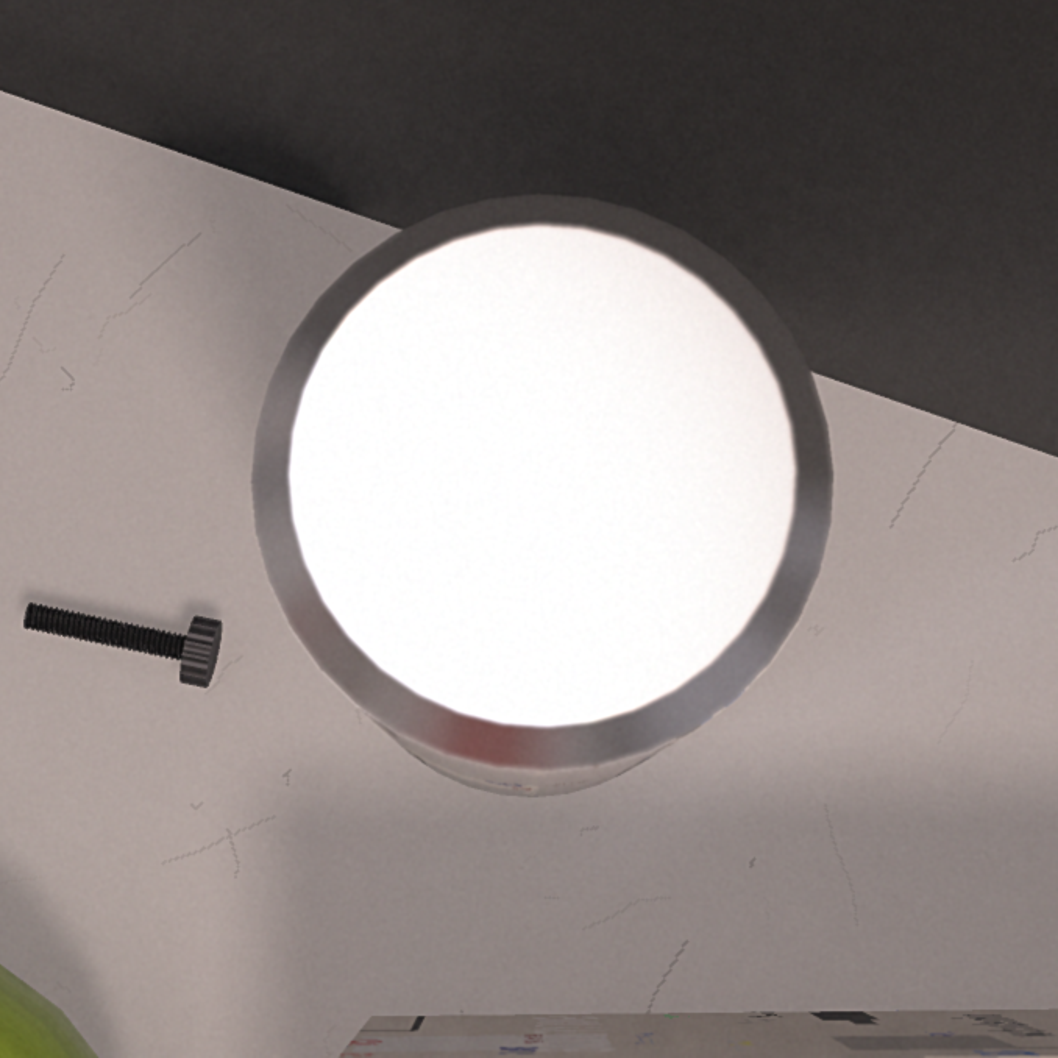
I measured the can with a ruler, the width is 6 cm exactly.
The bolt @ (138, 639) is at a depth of 40 cm.
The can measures 6 cm across.
